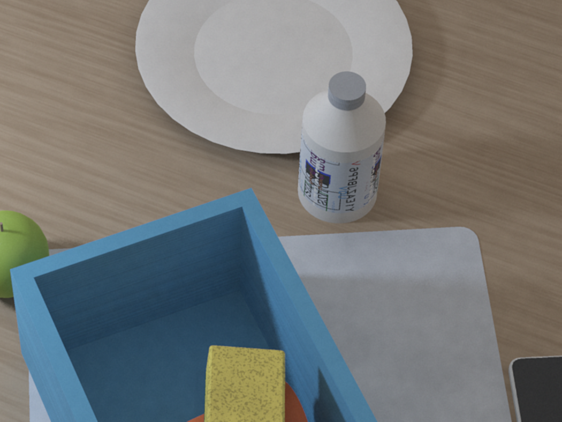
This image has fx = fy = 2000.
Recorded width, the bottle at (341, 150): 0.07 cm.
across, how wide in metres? About 0.07m, going by the photo. Is 0.07 cm a typo?
